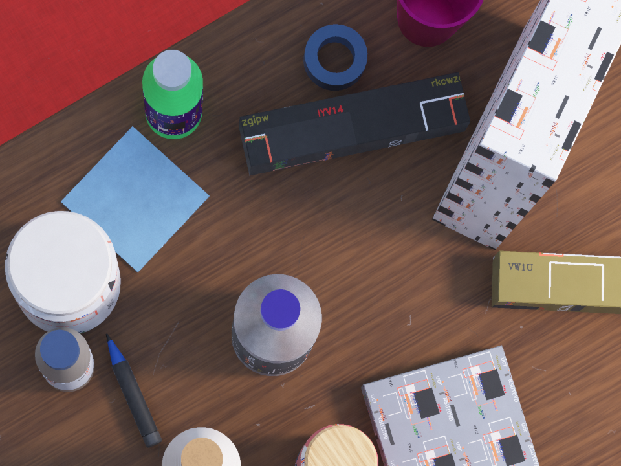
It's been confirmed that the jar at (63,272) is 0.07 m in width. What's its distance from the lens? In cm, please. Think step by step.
True size ≈ 7.0 cm (given)
Edges: (10, 290), (115, 255)
Size in pixels = √((115 - 10)² + (290 - 255)²) = 111 px
Focal length ≈ 2030 px
Distance = focal length · true size / size in pixels = 2030 · 7.0 / 111 = 128.0 cm
